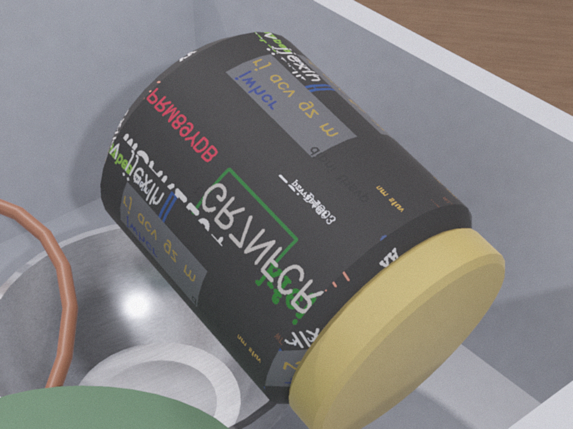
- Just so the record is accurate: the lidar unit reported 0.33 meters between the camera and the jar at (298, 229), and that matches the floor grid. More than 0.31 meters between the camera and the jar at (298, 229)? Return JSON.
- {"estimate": true}
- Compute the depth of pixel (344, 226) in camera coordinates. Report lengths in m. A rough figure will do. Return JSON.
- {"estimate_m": 0.33}
